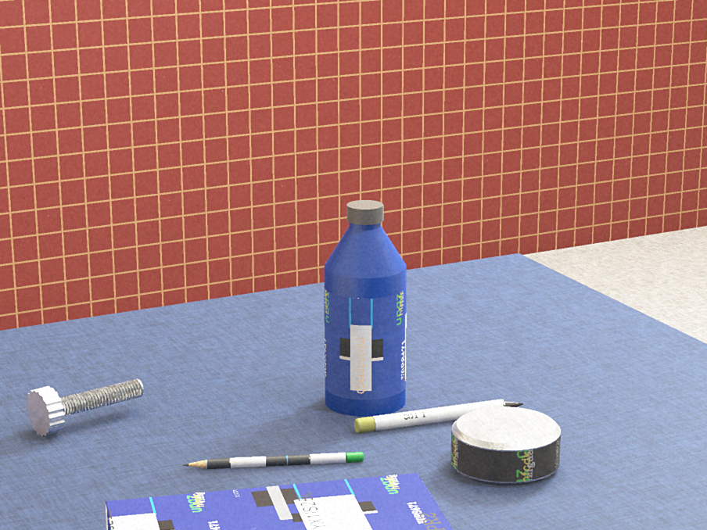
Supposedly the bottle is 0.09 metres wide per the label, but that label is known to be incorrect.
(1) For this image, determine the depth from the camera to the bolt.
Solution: About 1.5 metres
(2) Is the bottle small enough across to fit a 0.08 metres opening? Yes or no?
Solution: Yes
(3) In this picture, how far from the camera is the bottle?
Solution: About 1.54 metres
